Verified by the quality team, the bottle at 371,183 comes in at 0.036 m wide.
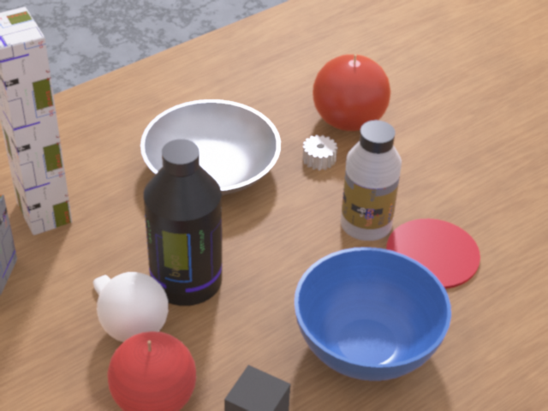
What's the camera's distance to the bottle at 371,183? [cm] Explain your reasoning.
Physical size: about 3.6 cm (your figure)
Opposite edges: (345, 176), (398, 184)
Size in pixels = sqrt((398 - 345)^2 + (184 - 176)^2) = 54 px
Focal length: about 1040 px
Distance from the camera = focal length * physical size / size in pixels = 1040 * 3.6 / 54 = 69.3 cm
